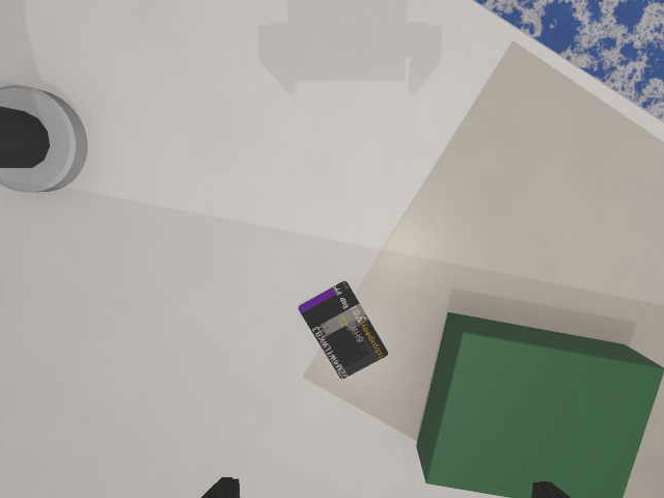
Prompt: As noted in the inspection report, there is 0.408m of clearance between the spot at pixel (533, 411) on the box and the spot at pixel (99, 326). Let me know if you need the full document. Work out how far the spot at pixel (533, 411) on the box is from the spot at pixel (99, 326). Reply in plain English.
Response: Straight-line distance, the spot at pixel (533, 411) on the box to the spot at pixel (99, 326): 0.408m.

